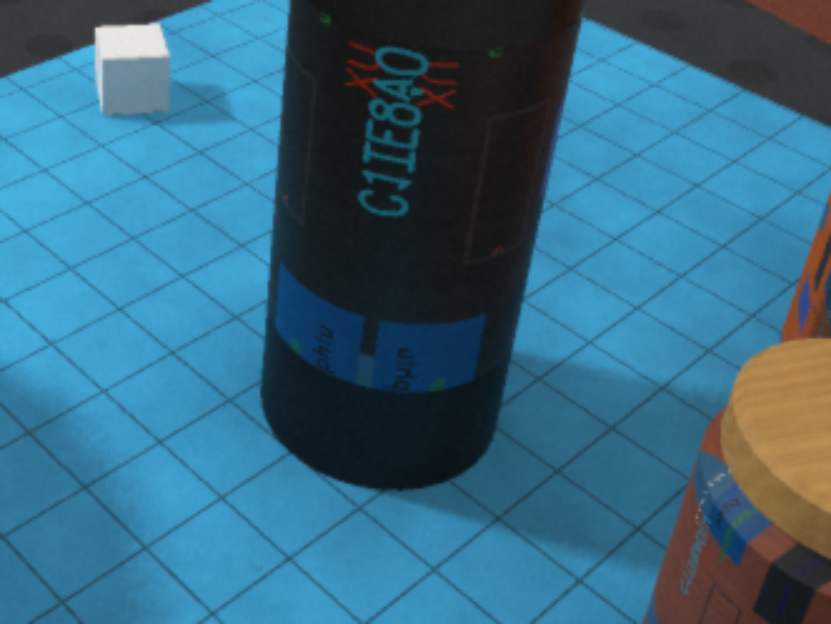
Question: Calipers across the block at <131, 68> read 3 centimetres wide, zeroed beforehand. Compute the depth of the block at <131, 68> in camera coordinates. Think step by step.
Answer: Physical size ~ 3.0 cm (your figure)
Edge pixels: (96, 70), (168, 70)
Size in pixels = 168 - 96 = 72 px
Focal length ~ 1320 px
Depth = focal length * physical size / size in pixels = 1320 * 3.0 / 72 = 55.0 cm
